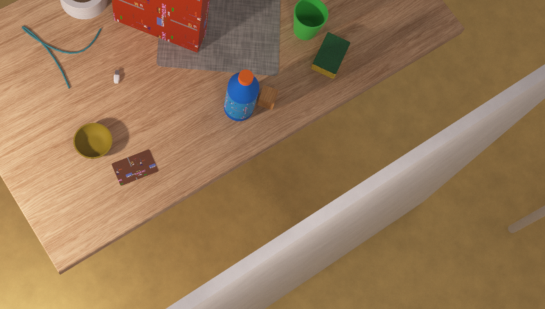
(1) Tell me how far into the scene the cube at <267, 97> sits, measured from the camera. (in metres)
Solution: Roughly 1.67 m
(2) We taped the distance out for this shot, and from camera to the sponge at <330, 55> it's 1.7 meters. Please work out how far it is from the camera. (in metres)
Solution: 1.7 m
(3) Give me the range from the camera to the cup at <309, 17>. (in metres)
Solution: Roughly 1.74 m
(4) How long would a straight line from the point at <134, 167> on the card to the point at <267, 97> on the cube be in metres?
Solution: Roughly 0.32 m
